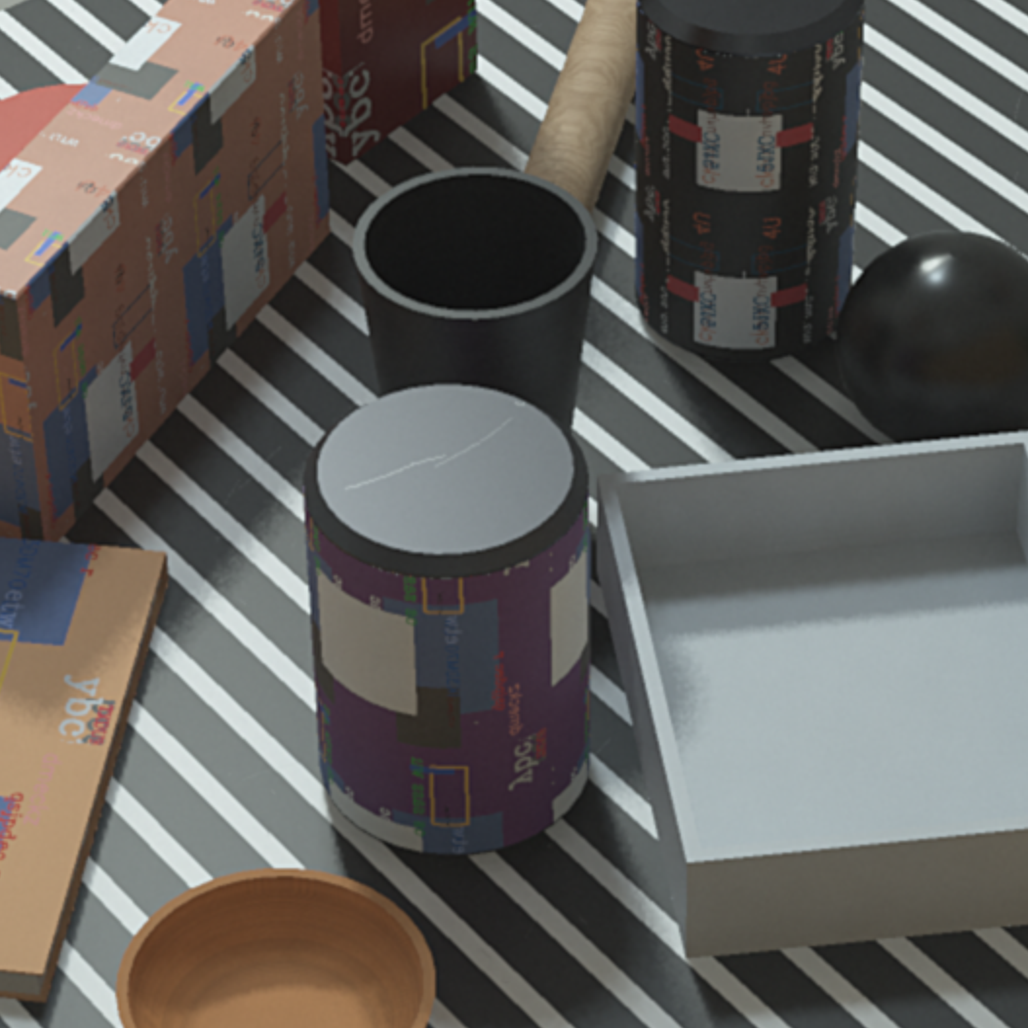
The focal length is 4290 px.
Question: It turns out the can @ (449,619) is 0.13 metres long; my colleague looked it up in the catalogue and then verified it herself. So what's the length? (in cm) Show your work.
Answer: Real size ≈ 13.0 cm (from the question)
There's nothing to calculate: the length is 13.0 cm.
